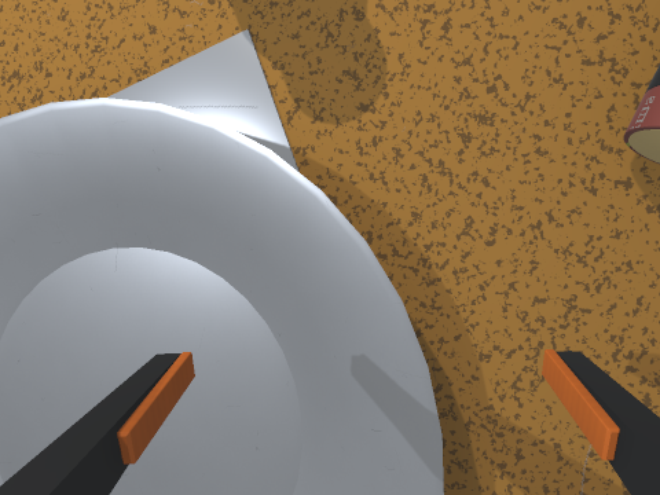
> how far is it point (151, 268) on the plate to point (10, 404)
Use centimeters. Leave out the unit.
8.9
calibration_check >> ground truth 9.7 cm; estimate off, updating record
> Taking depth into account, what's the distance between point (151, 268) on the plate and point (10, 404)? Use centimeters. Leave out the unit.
9.7
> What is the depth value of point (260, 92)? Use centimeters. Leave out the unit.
17.7
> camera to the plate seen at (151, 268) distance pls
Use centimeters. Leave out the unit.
18.7
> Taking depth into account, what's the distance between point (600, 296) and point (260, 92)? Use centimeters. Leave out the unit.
15.5
